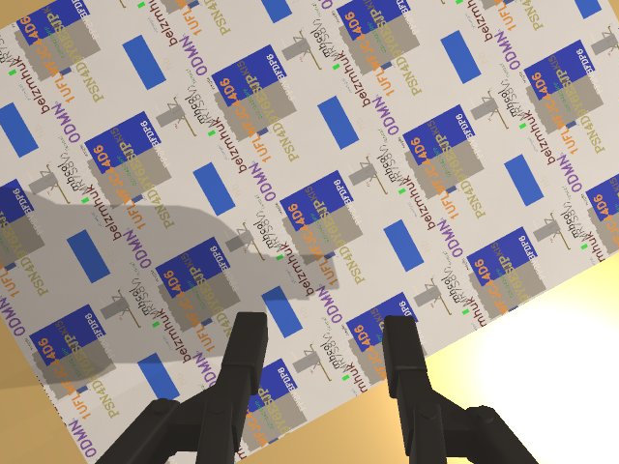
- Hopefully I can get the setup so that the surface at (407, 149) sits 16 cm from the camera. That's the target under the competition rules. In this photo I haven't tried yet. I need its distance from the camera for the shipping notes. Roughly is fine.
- Roughly 19 cm.
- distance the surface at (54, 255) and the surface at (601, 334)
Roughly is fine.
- roughly 24 cm
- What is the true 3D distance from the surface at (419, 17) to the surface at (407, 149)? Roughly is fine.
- Close to 6 cm.
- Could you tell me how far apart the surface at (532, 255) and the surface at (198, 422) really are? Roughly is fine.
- Estimated: 15 cm.
